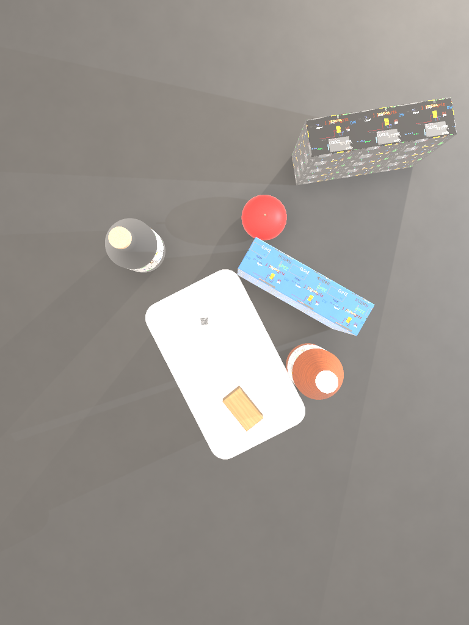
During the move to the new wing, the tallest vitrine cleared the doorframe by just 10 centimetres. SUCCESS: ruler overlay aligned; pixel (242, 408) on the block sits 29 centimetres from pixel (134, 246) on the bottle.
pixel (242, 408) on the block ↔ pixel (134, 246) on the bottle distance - 29 centimetres
